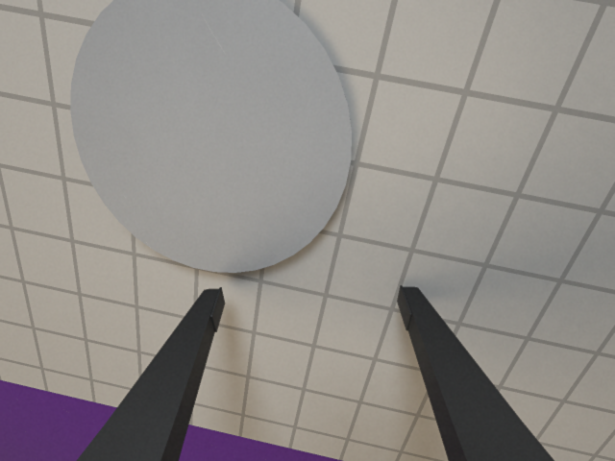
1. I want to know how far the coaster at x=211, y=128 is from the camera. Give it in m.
0.113 meters
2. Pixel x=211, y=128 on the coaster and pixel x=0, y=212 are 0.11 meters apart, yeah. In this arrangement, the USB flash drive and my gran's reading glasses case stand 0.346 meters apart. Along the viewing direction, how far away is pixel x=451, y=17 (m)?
0.096 meters
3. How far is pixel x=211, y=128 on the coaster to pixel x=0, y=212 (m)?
0.11 meters
